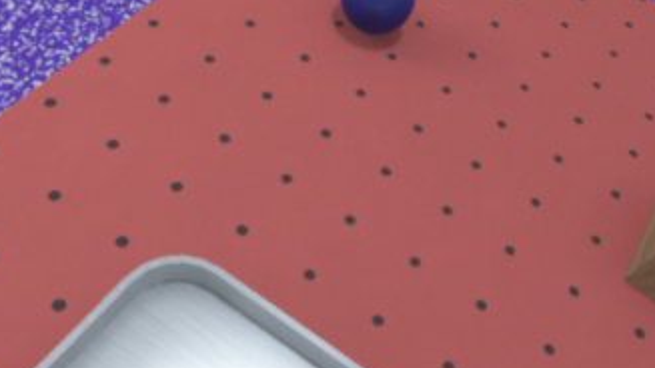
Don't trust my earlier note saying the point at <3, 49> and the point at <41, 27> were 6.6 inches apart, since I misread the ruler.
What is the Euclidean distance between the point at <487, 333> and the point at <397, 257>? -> 2.8 inches
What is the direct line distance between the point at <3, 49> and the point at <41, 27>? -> 3.6 inches
